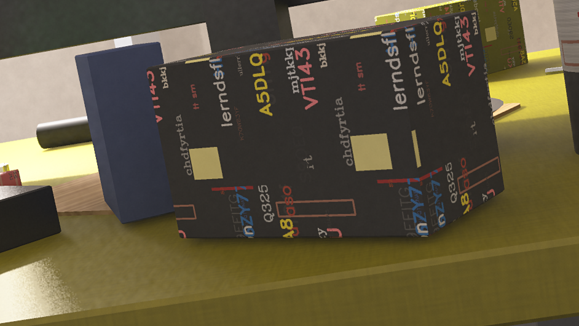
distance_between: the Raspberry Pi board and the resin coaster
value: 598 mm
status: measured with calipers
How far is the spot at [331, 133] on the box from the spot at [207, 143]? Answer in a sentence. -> The straight-line distance between the spot at [331, 133] on the box and the spot at [207, 143] is 62 mm.
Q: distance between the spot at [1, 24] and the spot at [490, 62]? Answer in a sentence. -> As the crow flies, the spot at [1, 24] to the spot at [490, 62] is 429 mm.
